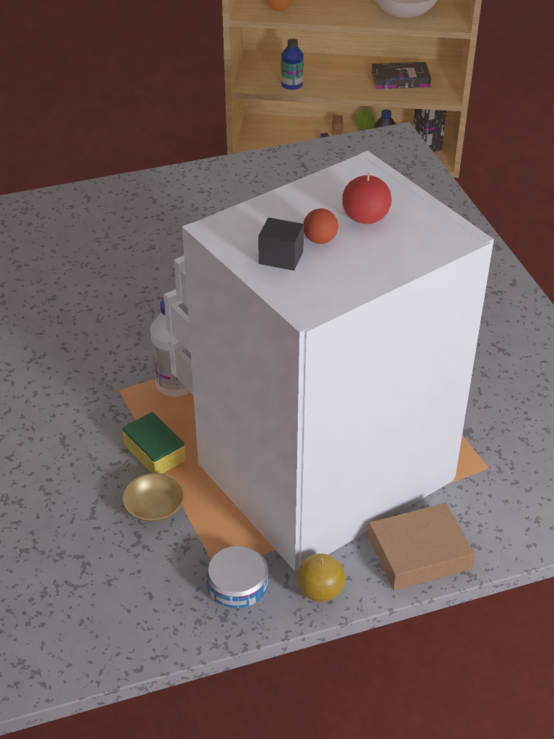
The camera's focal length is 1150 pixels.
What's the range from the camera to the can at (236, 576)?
Around 5.1 feet

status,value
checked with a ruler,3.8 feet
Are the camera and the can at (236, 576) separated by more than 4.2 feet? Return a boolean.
False

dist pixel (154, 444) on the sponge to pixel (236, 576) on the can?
Around 0.7 feet

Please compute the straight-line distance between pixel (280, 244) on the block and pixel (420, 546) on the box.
Around 1.2 feet

